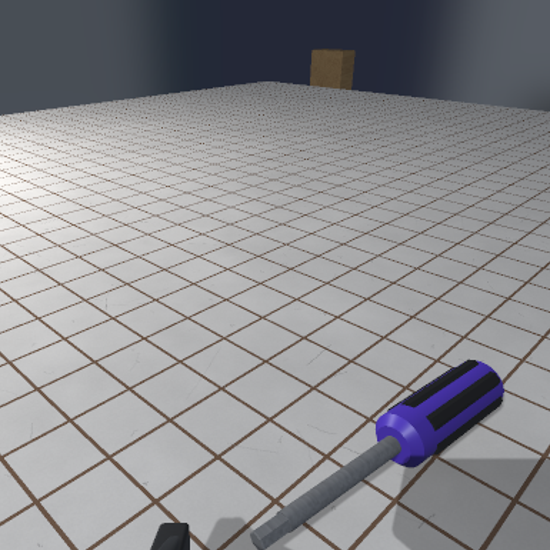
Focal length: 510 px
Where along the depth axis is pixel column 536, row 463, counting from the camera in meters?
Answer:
0.176 m
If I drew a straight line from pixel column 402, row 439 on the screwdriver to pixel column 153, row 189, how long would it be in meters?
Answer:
0.345 m
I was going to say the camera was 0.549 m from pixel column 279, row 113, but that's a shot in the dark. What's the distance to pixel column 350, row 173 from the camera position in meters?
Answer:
0.503 m
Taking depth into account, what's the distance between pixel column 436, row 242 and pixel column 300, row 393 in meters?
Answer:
0.19 m
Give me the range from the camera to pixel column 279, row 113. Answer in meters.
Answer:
0.797 m
